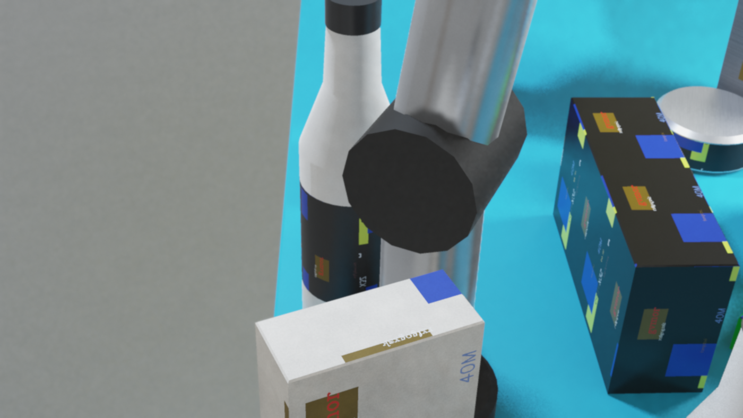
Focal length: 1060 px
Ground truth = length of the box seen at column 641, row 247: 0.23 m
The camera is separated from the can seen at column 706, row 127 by 0.92 m.
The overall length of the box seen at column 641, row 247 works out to 0.23 m.
